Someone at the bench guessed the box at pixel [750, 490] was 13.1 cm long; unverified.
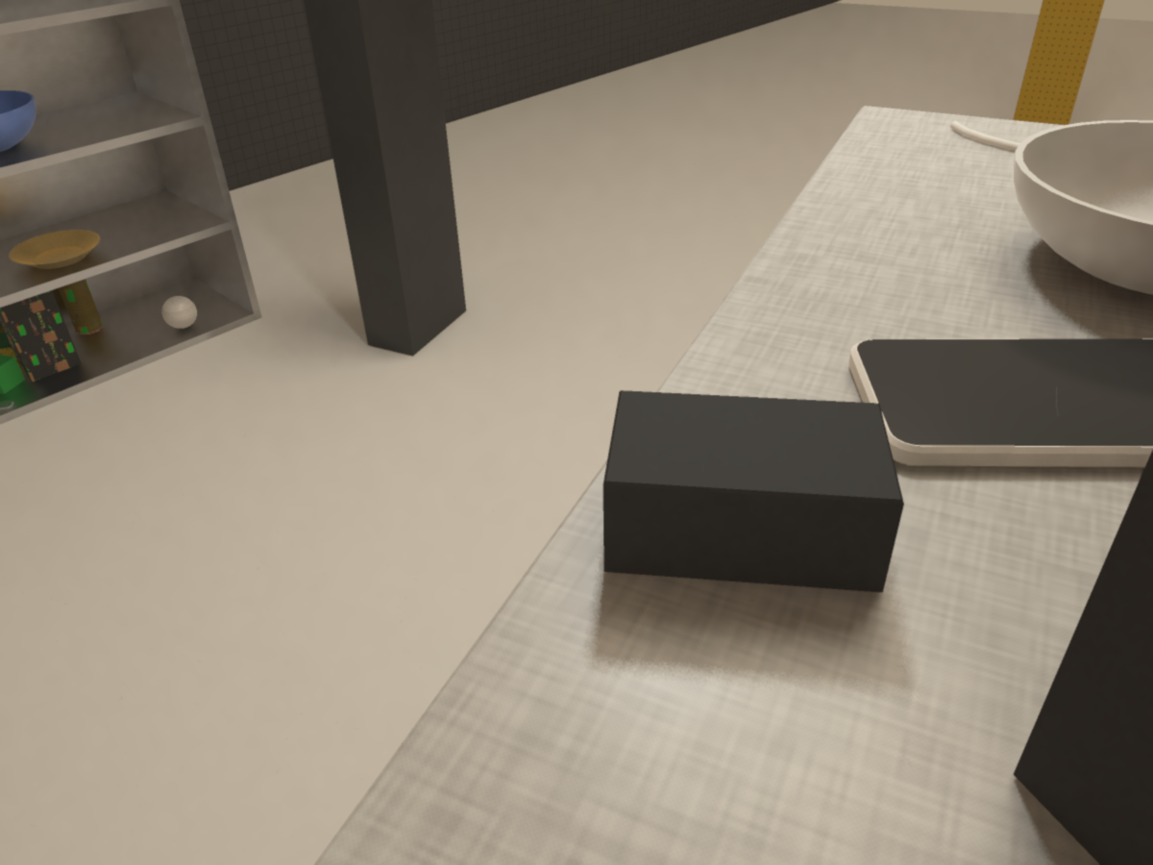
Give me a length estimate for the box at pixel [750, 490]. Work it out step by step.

Depth ≈ 23.1 cm
Opposite edges: (604, 477), (902, 499)
Span in pixels = √((902 - 604)² + (499 - 477)²) = 299 px
Focal length ≈ 910 px
True span = depth × span in pixels / focal length = 23.1 × 299 / 910 = 7.6 cm
